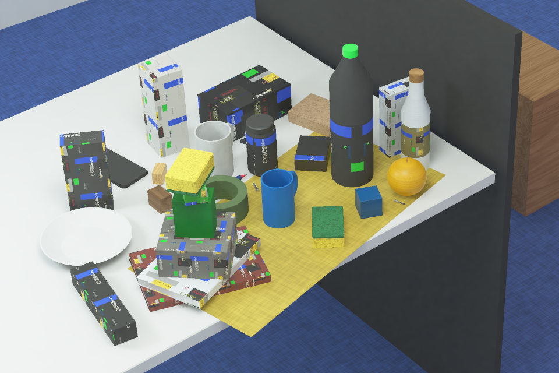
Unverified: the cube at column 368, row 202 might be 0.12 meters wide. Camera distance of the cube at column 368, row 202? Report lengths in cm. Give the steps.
Real span ≈ 5.7 cm
Opposite edges: (355, 204), (382, 200)
Span in the image = √((382 − 355)² + (204 − 200)²) = 27 px
Focal length ≈ 1460 px
Depth = focal length × real span ÷ span in the image = 1460 × 5.7 ÷ 27 = 308.2 cm
